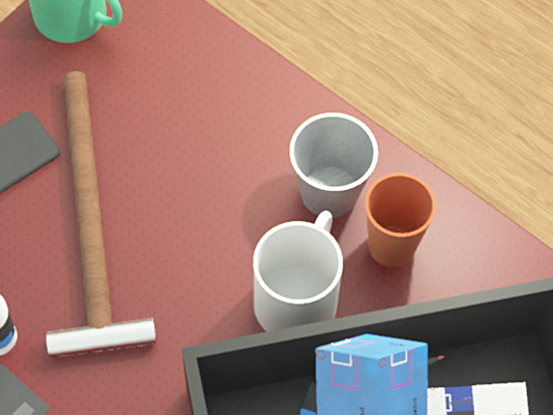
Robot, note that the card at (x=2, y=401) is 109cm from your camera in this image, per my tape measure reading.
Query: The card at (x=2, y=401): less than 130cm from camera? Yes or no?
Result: Yes
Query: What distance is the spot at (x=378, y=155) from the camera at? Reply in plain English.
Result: That's 118cm.
